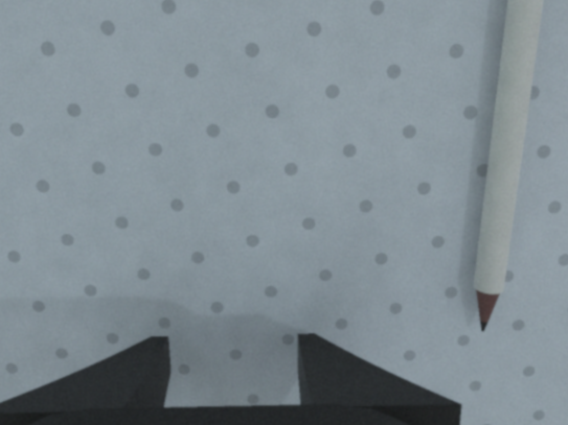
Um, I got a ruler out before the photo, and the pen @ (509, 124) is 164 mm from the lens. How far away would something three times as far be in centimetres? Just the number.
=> 49.2
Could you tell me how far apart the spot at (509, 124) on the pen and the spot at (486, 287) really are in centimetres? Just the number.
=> 5
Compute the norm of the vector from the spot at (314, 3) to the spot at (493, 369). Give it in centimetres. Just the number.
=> 13.3
